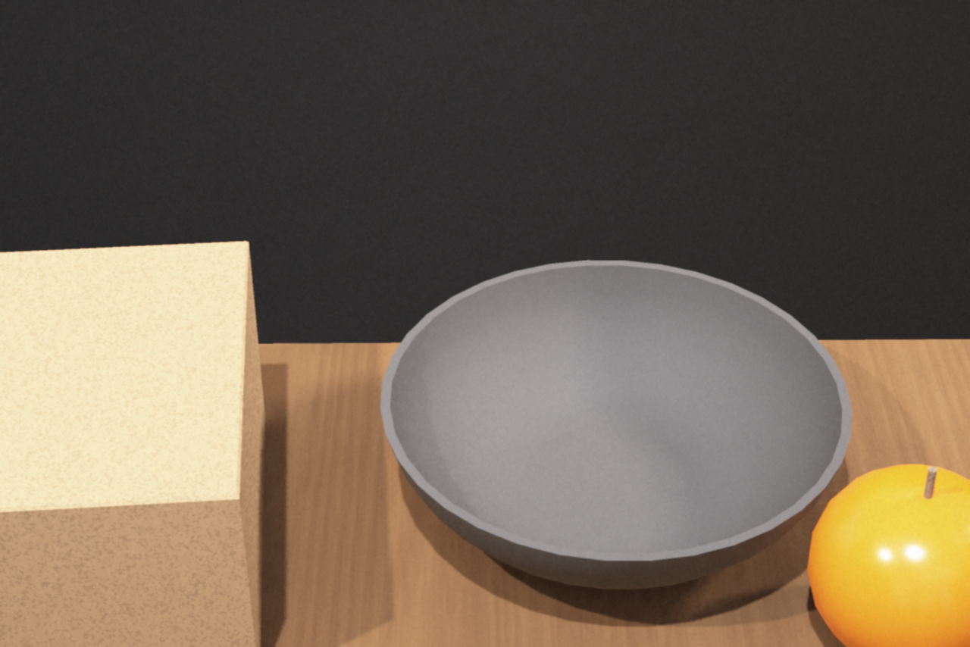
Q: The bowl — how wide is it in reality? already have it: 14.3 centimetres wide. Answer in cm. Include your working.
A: True size = 14.3 cm (given)
So the width is 14.3 cm.
